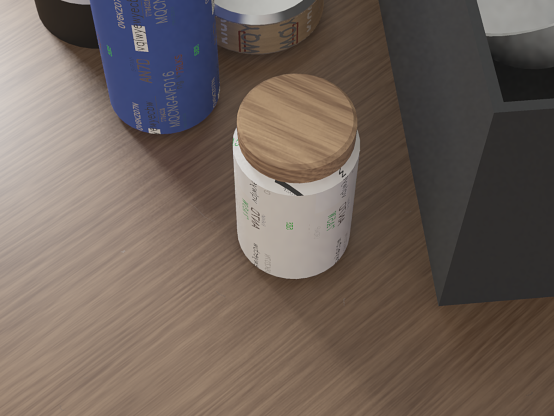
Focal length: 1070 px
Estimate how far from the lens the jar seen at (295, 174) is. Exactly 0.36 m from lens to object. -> 0.36 m.
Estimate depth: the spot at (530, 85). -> 0.473 m.
